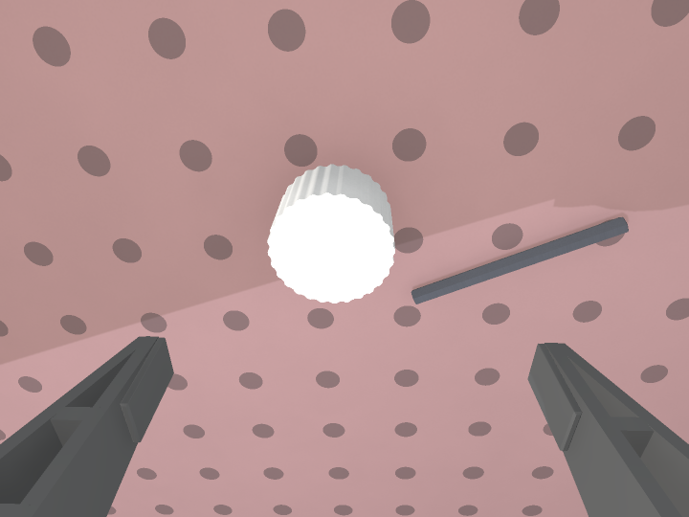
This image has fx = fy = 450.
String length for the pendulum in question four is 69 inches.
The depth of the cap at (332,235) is 6 inches.
